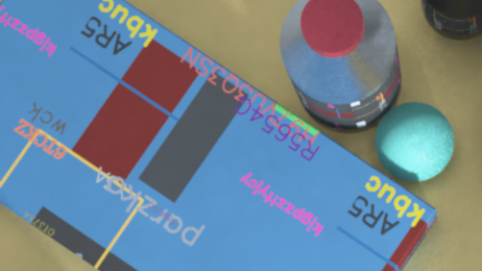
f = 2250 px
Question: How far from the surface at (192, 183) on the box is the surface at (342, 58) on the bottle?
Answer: About 14 cm.

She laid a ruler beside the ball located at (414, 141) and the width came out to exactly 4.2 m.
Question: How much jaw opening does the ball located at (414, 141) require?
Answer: It looks closer to 4.2 cm, so I'd double-check that 4.2 m.

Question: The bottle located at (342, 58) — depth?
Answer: Maybe 109 cm.

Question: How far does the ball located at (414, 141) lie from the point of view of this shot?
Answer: Close to 119.3 cm.

